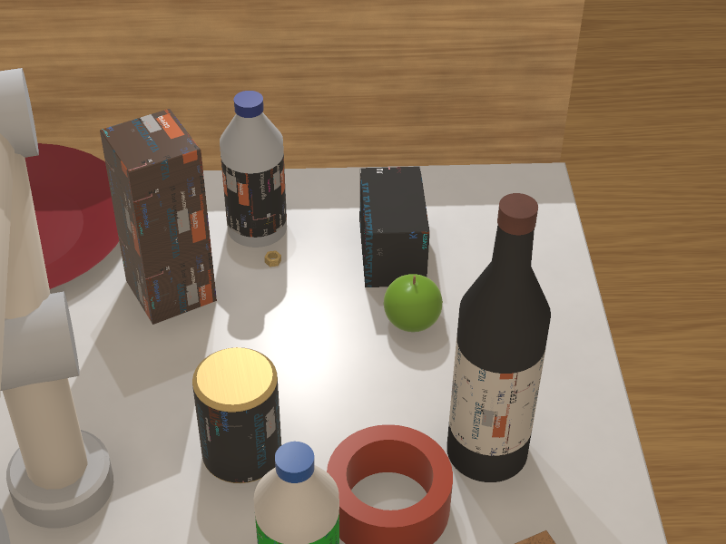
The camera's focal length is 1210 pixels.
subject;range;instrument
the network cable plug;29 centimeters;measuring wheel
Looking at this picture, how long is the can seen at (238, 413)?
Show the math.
Depth ≈ 108.1 cm
Endpoints: (232, 348), (242, 482)
Size in pixels = √((242 − 232)² + (482 − 348)²) = 134 px
Actual size = depth × size in pixels ÷ focal length = 108.1 × 134 ÷ 1210 = 12.0 cm
